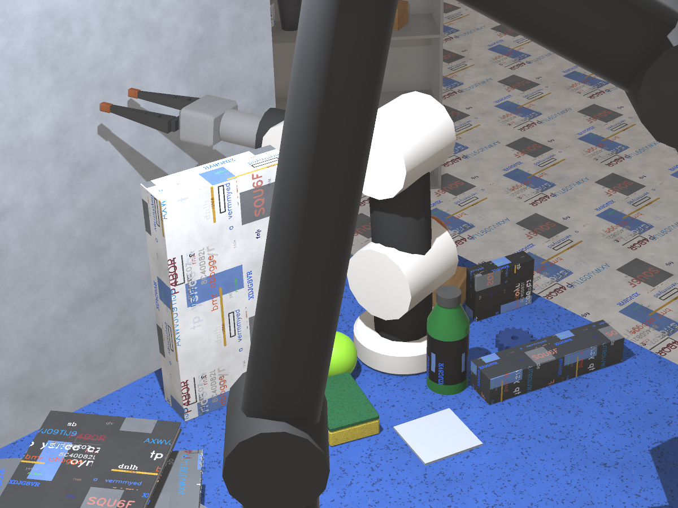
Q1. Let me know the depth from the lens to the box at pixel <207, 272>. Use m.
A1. In camera coordinates, the box at pixel <207, 272> has a depth of 1.55 meters.

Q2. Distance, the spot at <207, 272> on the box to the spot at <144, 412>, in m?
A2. A string stretched from the spot at <207, 272> on the box to the spot at <144, 412> would measure 0.22 meters.

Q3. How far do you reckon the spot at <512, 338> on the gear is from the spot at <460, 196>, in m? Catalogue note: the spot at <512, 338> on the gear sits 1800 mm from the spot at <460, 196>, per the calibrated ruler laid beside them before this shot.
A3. The 3D distance between the spot at <512, 338> on the gear and the spot at <460, 196> comes to 1.8 meters.

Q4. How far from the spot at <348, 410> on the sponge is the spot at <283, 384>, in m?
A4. The spot at <348, 410> on the sponge and the spot at <283, 384> are 0.36 meters apart.

